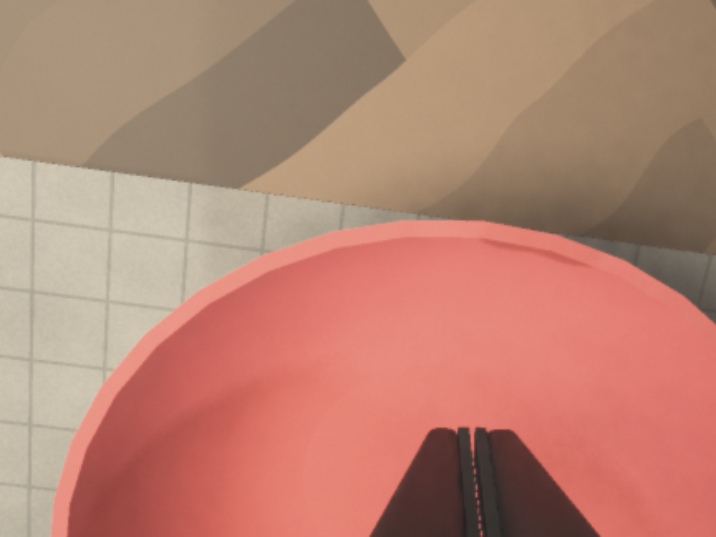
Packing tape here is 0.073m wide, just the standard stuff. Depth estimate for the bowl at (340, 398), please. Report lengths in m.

I'd estimate 0.204m.

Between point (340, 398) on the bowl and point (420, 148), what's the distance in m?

roughly 0.062m

